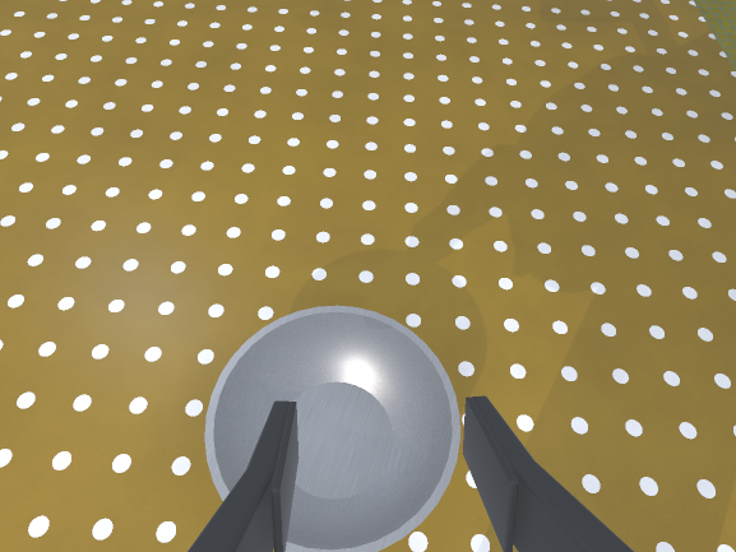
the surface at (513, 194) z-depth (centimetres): 28.2
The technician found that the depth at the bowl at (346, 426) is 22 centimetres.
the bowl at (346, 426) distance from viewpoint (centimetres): 22
